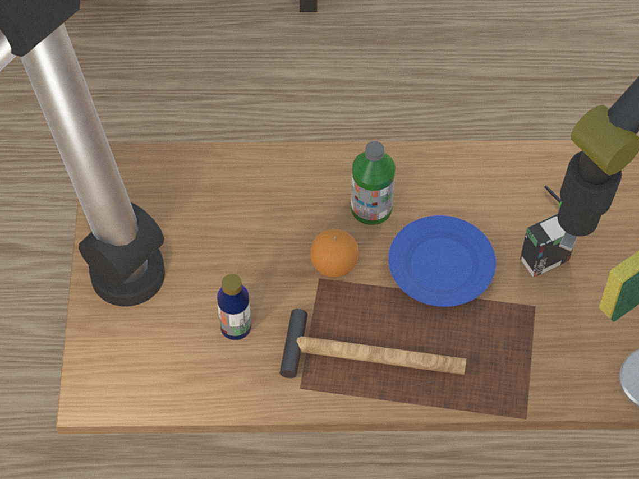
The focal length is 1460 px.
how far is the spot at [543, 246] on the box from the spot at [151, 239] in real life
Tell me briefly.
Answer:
Roughly 61 cm in a straight line.
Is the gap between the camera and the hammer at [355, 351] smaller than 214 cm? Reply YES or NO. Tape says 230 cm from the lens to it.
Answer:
NO
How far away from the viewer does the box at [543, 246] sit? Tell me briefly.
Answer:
The camera is 233 cm from the box at [543, 246].
